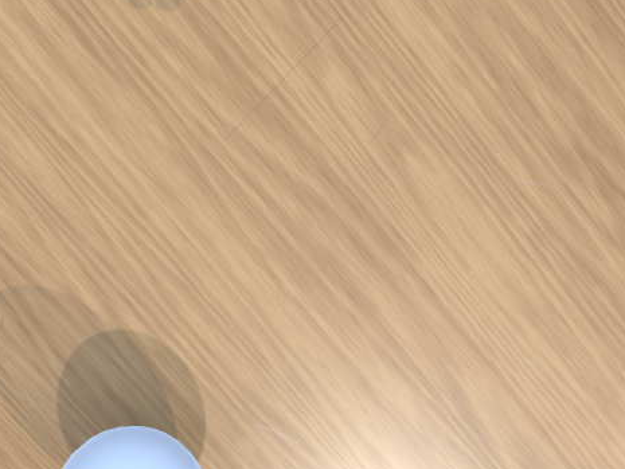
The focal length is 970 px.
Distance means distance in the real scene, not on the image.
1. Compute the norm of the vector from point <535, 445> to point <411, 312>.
~5.2 centimetres
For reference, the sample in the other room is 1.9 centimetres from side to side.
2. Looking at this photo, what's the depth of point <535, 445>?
The depth is 26.8 centimetres.
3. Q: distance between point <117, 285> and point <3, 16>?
Approximately 7.4 centimetres.
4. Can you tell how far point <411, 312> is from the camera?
It's roughly 25.8 centimetres from the lens.
